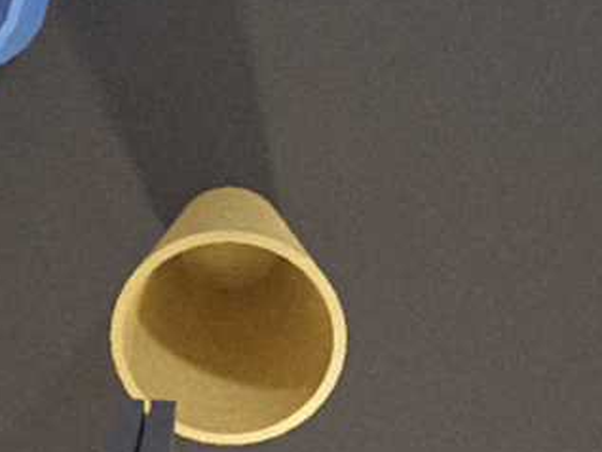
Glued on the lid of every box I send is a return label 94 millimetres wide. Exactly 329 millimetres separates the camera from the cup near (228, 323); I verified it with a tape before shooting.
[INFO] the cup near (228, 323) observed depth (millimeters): 329
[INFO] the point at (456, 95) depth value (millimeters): 352
